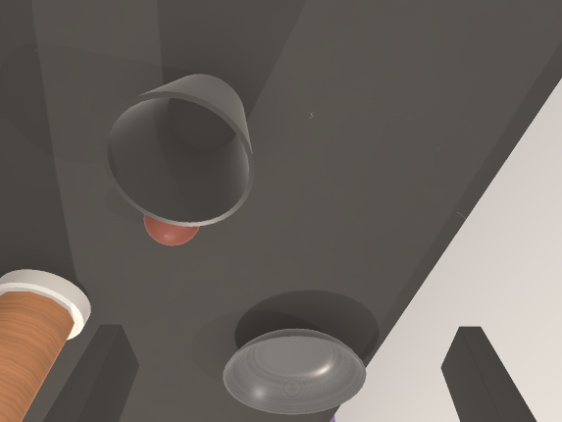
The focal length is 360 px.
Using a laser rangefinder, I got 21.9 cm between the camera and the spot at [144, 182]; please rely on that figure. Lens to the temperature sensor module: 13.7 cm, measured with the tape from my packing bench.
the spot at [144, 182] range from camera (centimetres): 21.9
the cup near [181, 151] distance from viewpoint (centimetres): 25.7
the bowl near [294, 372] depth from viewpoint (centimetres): 44.1
